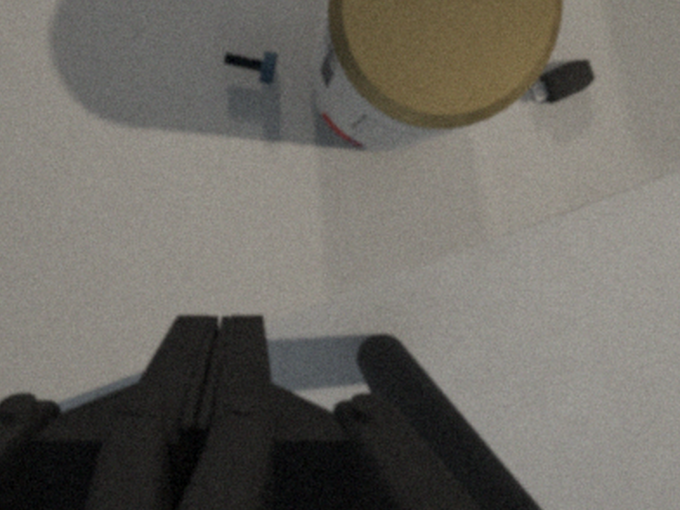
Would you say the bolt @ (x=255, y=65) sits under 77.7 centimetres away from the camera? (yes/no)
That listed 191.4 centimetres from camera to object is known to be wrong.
yes

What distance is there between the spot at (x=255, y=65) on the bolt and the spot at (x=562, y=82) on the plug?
Close to 14.7 centimetres.

